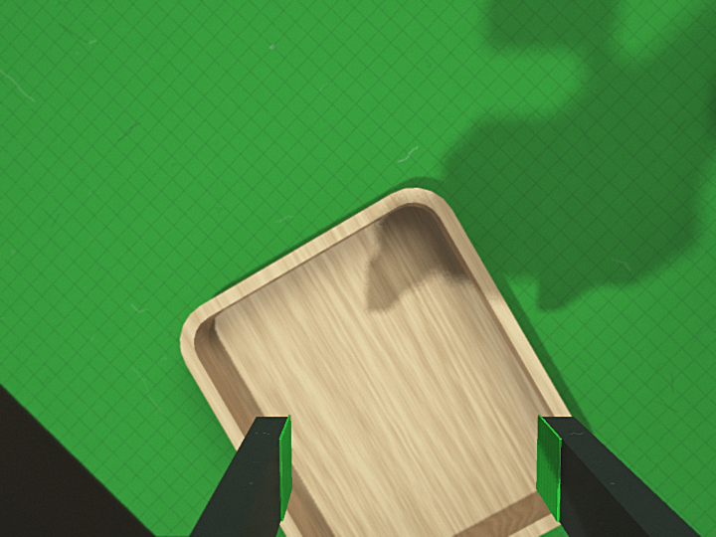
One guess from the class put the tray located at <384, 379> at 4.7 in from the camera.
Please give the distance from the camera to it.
11.6 in
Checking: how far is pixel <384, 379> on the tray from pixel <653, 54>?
8.8 in
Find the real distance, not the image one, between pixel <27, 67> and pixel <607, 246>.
13 in
